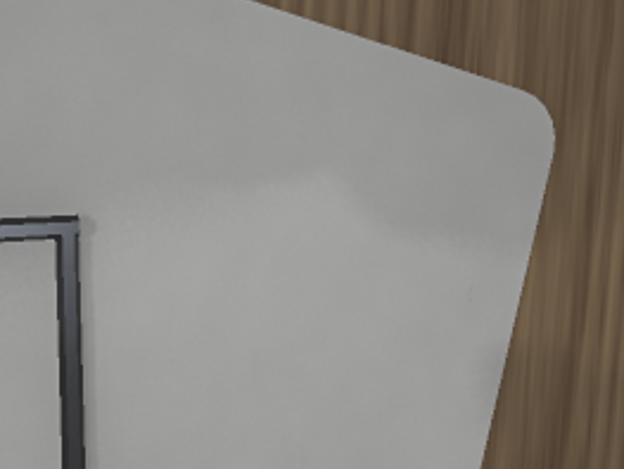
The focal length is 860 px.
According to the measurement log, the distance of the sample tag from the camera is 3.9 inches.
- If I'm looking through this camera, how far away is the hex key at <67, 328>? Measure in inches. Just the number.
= 7.9
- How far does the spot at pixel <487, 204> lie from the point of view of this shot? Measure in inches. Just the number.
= 9.8
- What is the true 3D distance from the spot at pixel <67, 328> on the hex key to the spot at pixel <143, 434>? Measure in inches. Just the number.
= 1.4
